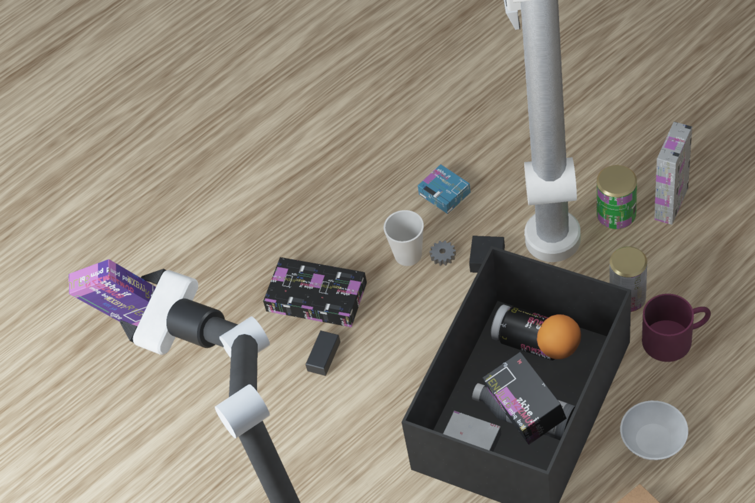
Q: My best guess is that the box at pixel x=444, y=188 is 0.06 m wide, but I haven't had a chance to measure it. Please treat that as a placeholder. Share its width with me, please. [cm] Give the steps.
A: Distance from the camera ≈ 320.3 cm
Edge pixels: (426, 176), (461, 200)
Apparent size = √((461 − 426)² + (200 − 176)²) = 42 px
Focal length ≈ 1670 px
Actual size = distance from the camera × apparent size / focal length = 320.3 × 42 / 1670 = 8.1 cm
